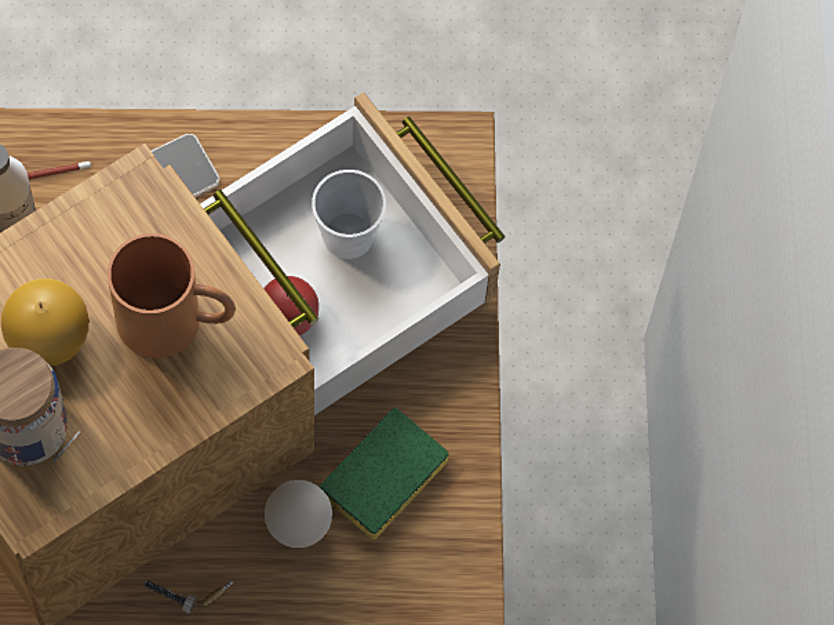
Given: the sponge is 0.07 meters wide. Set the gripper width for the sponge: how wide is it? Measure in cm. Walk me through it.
True size = 7.0 cm, as given
So the width is 7.0 cm.
